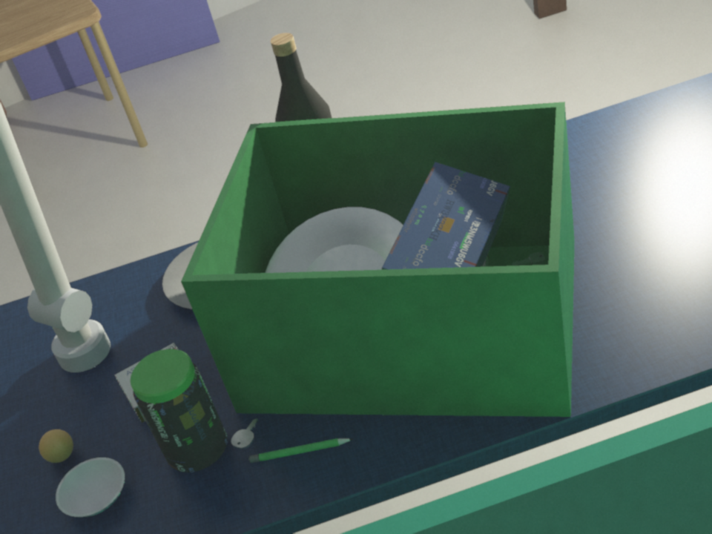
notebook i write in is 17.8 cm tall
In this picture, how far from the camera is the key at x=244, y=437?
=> 117.1 cm
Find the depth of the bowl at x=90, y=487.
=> 115.8 cm
